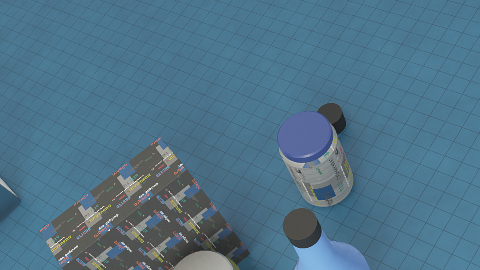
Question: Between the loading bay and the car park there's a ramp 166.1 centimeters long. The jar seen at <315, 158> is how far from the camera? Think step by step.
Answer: Actual span: about 7.0 cm
Edges: (289, 171), (341, 146)
Apparent span = sqrt((341 - 289)^2 + (171 - 146)^2) = 58 px
Focal length: about 750 px
Distance from the camera = focal length * actual span / apparent span = 750 * 7.0 / 58 = 90.5 cm
